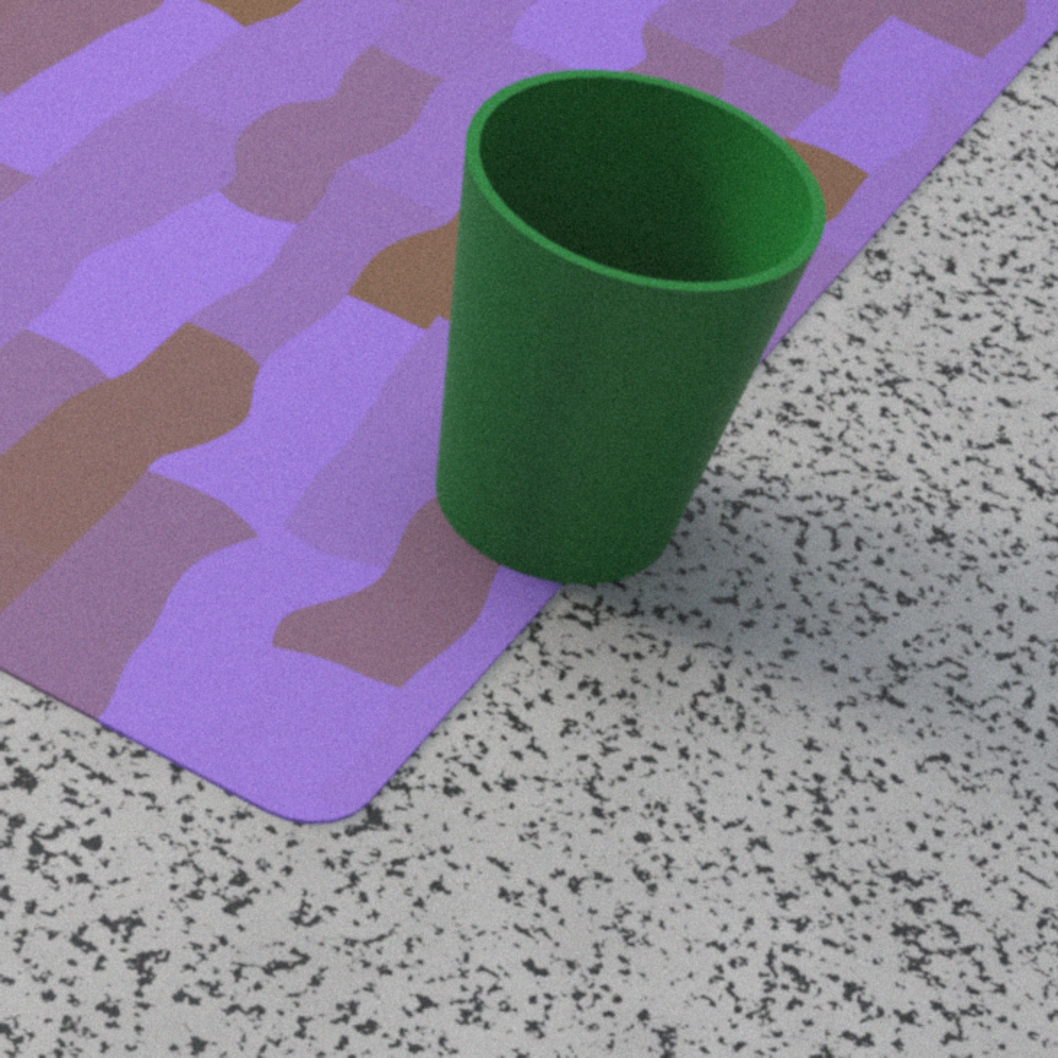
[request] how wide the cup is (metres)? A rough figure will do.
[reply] ~0.07m
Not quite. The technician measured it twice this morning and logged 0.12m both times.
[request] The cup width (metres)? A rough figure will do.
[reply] 0.12m
